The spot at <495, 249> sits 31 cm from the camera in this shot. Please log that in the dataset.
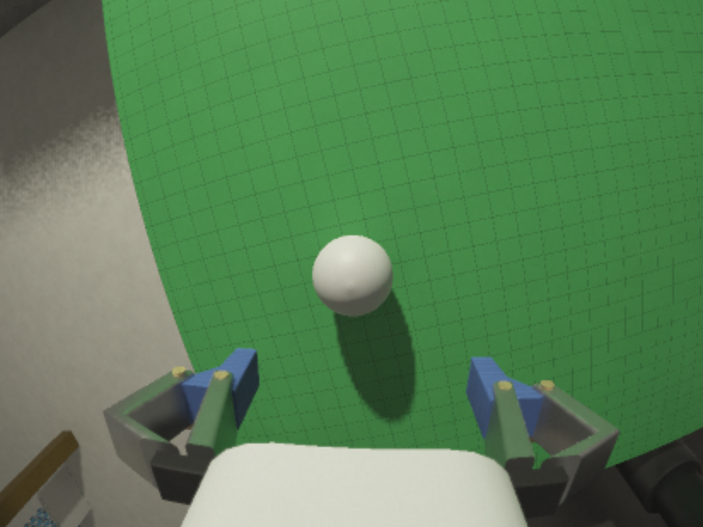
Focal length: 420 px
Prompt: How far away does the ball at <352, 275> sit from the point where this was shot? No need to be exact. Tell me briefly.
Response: It's 26 cm away.

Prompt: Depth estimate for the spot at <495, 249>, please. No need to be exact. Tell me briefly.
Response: It's 31 cm, as stated.

